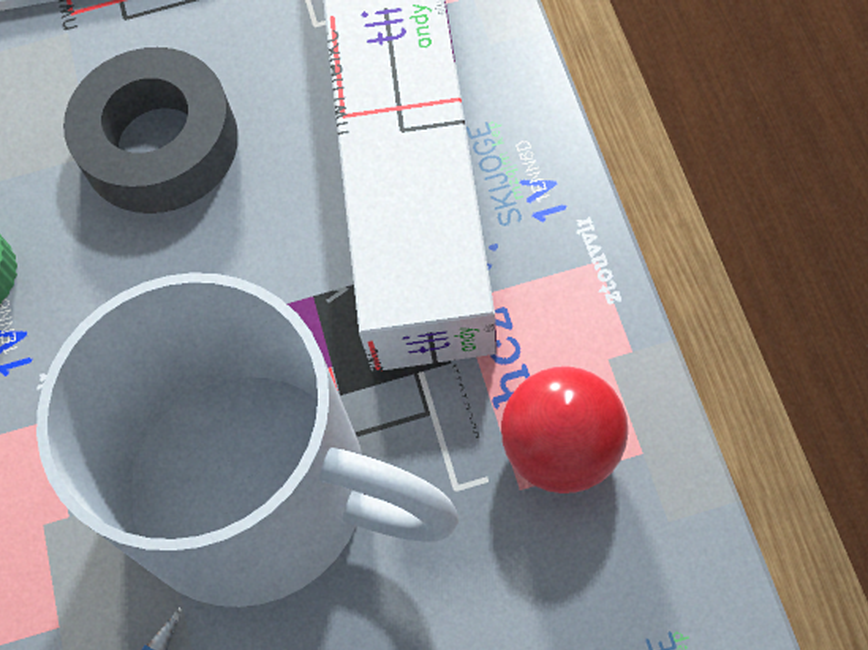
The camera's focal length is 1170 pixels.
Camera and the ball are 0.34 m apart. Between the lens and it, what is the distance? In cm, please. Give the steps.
Distance = 34.0 cm (from the question)
So the depth is 34.0 cm.
